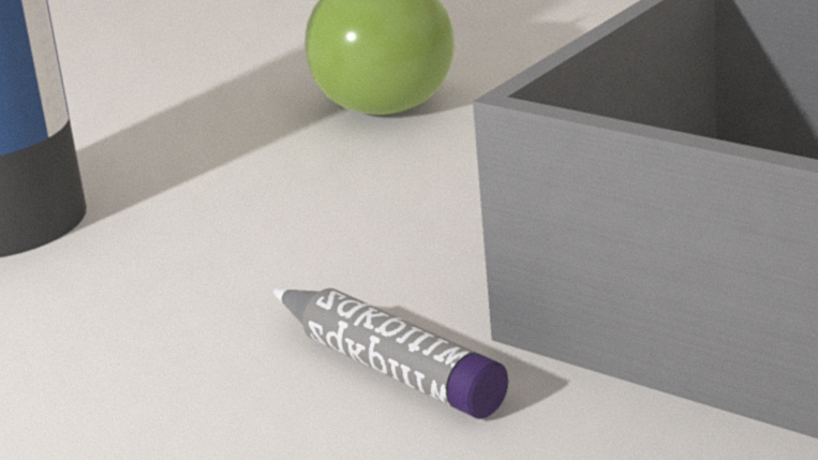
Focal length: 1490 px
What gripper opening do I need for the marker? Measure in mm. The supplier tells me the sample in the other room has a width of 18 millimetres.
17 mm

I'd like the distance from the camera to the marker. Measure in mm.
452 mm

